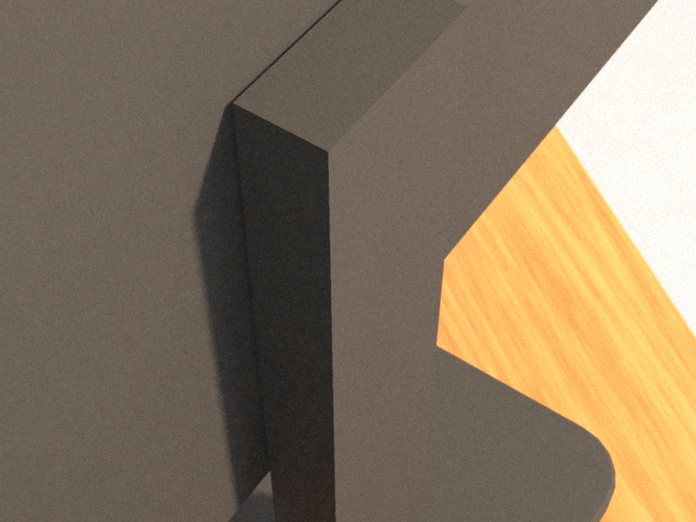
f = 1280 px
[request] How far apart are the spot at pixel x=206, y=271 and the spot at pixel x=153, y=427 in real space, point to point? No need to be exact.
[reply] Around 4cm
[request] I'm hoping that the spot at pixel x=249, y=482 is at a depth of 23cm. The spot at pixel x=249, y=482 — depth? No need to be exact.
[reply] Around 39cm
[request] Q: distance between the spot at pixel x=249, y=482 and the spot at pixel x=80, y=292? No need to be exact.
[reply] Around 15cm
